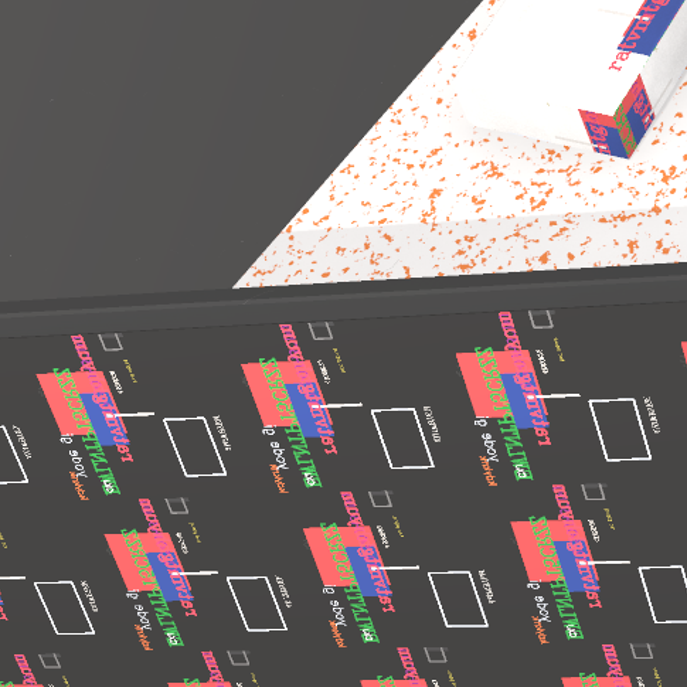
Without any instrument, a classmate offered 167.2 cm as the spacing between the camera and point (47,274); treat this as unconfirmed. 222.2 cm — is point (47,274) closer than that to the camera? yes
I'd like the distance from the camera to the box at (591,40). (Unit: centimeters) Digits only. 140.1
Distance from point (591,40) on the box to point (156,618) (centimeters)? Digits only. 33.6
